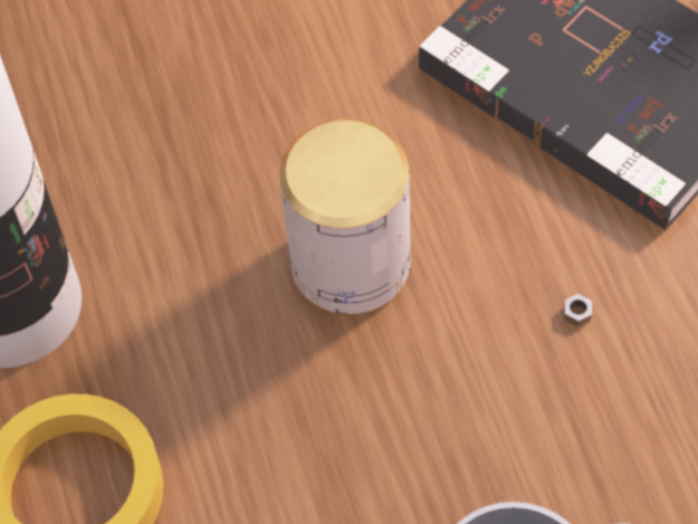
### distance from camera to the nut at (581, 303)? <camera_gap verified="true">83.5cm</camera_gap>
83.5cm

